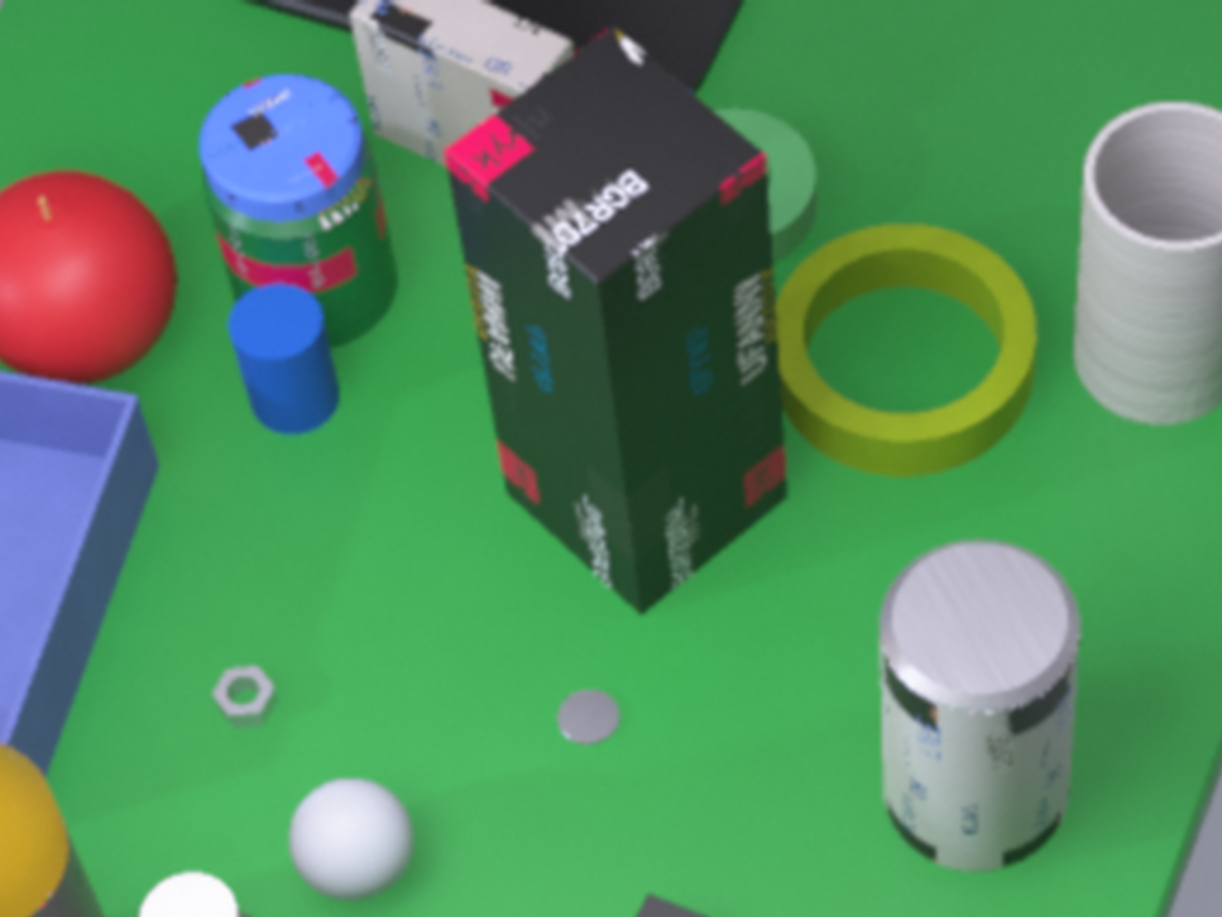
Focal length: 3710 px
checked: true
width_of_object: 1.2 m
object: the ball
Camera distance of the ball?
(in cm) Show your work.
1.2 m can't be right, so I'll go by the picture.
Real span ~ 4.1 cm
Endpoints: (290, 839), (410, 839)
Apparent span = 410 - 290 = 120 px
Distance from the camera = focal length * real span / apparent span = 3710 * 4.1 / 120 = 126.8 cm
